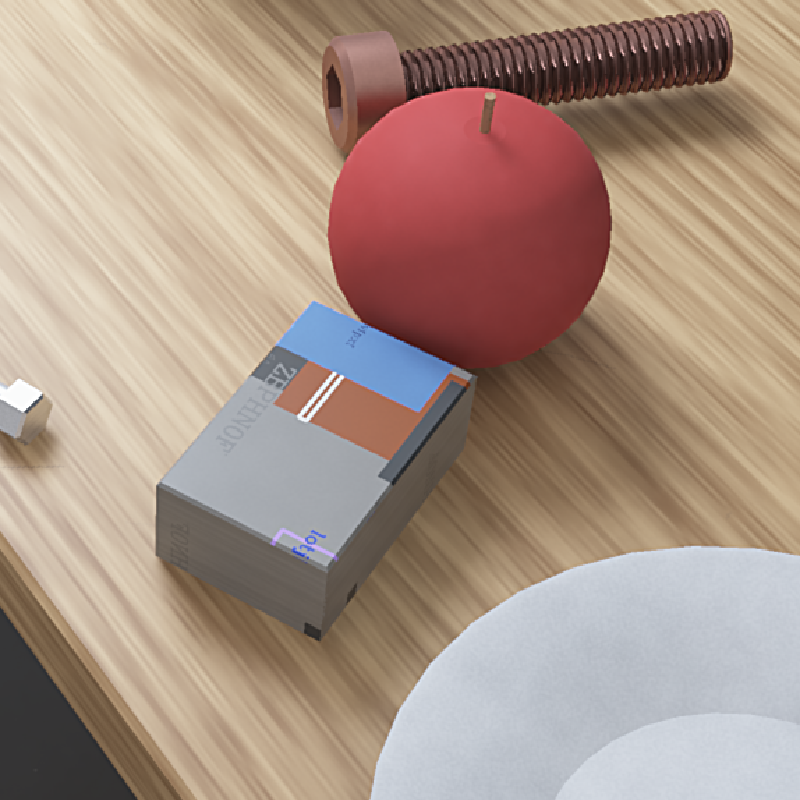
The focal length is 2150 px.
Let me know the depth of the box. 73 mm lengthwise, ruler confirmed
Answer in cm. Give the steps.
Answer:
Physical size ≈ 7.3 cm (given)
Edge pixels: (219, 588), (402, 342)
Size in the image = √((402 - 219)² + (588 - 342)²) = 307 px
Depth = focal length × physical size / size in the image = 2150 × 7.3 / 307 = 51.1 cm
